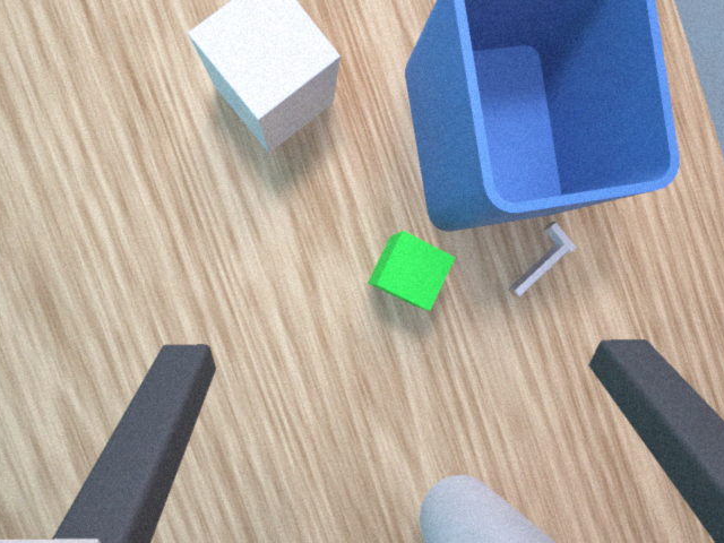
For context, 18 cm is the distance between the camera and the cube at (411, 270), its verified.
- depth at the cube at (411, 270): 18 cm.
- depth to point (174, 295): 19 cm.
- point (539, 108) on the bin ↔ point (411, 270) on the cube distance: 13 cm.
